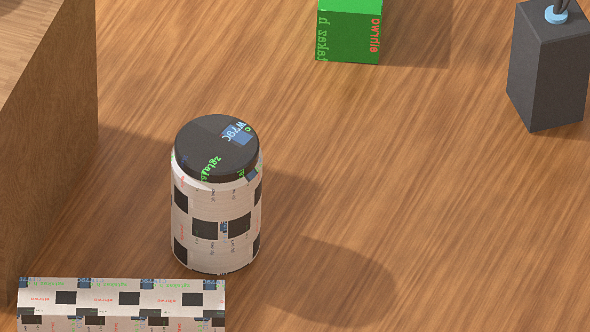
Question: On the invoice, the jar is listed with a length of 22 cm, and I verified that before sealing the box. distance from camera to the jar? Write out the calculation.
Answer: Real size ≈ 22.0 cm (given)
Edges: (216, 114), (216, 275)
Size in pixels = 275 - 114 = 161 px
Focal length ≈ 2910 px
Distance from the camera = focal length × real size / size in pixels = 2910 × 22.0 / 161 = 397.6 cm
